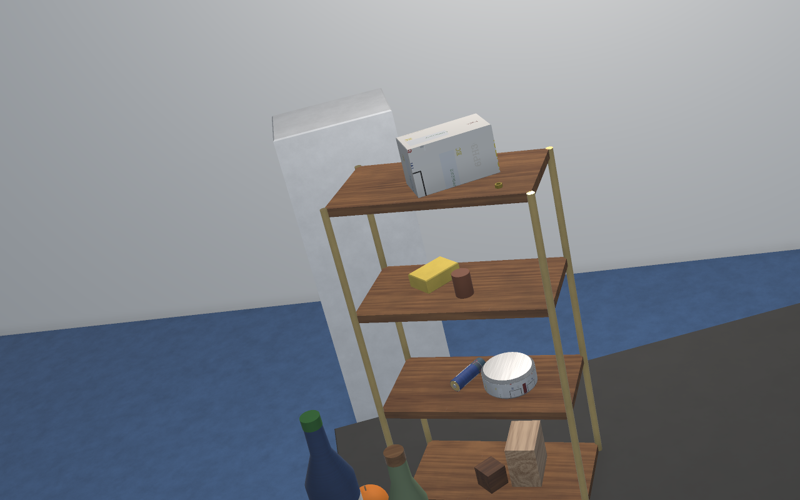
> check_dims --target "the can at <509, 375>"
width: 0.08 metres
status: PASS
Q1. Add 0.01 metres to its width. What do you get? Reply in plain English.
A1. Going by the figure you gave, it's 0.09 metres.

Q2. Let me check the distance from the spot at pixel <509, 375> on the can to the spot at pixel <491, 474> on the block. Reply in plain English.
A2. Measured in 3D, the distance from the spot at pixel <509, 375> on the can to the spot at pixel <491, 474> on the block is 0.18 metres.

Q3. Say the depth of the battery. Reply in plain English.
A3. The depth of the battery is 1.47 metres.

